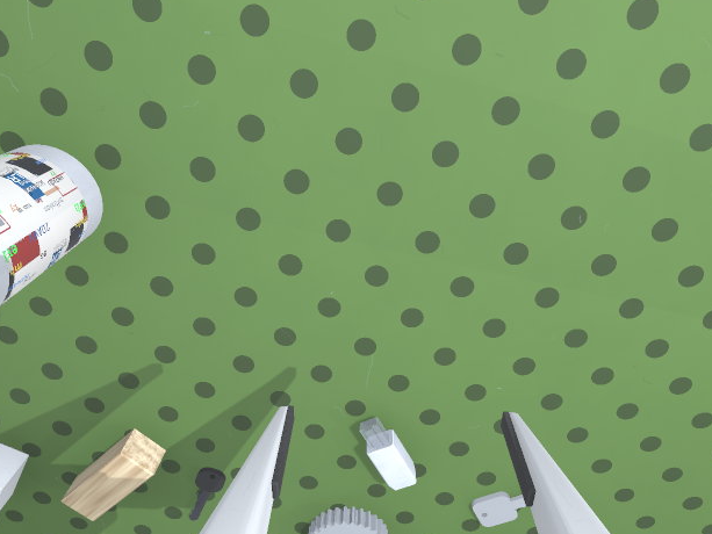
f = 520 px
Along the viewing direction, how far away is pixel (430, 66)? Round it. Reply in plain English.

It's 22 centimetres away.

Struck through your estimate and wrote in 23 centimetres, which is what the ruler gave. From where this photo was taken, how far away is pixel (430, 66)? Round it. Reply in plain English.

That's given as 23 centimetres.

